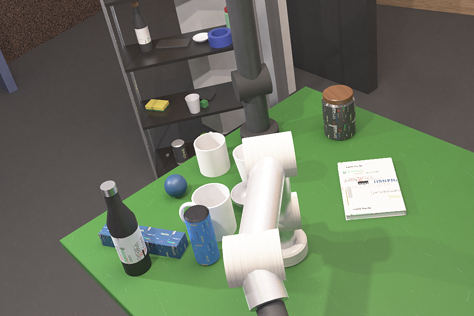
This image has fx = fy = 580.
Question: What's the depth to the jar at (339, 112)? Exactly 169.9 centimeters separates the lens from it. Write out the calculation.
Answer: Depth ≈ 169.9 cm, as given
Answer: 169.9 cm
